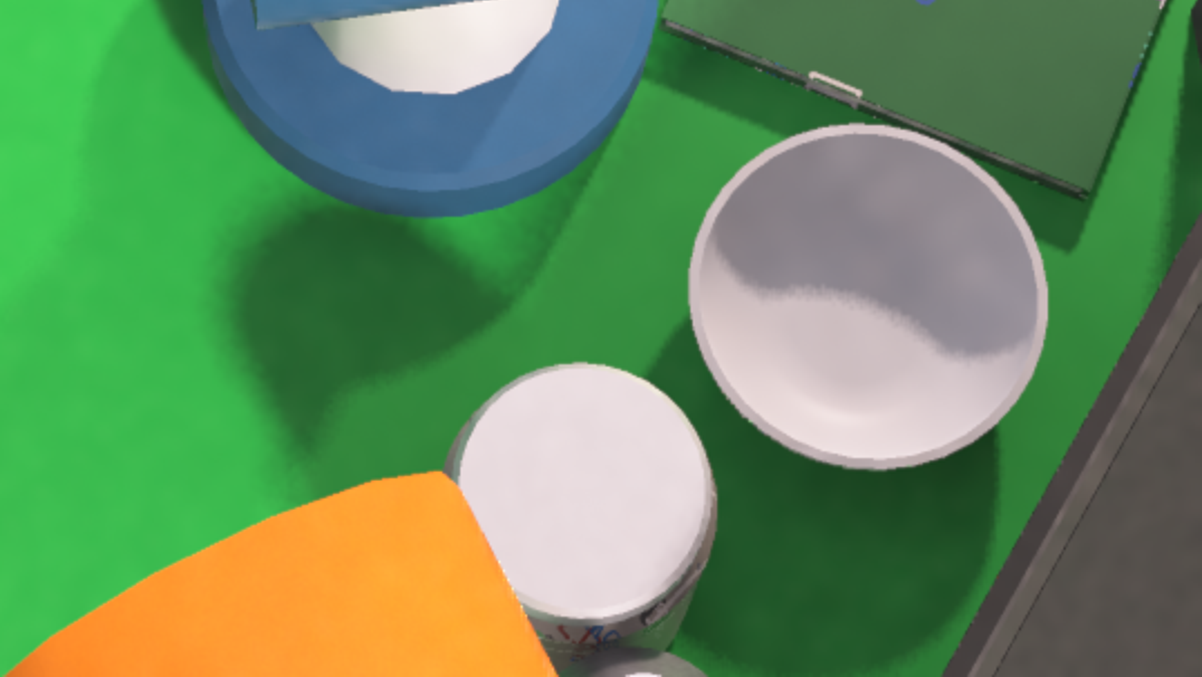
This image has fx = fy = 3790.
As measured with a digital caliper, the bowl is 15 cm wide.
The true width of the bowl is 15 cm.
